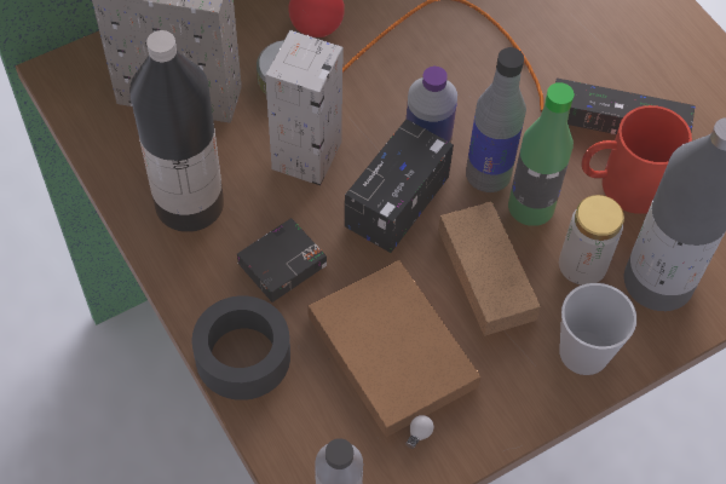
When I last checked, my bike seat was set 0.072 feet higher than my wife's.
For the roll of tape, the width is 0.4 feet.
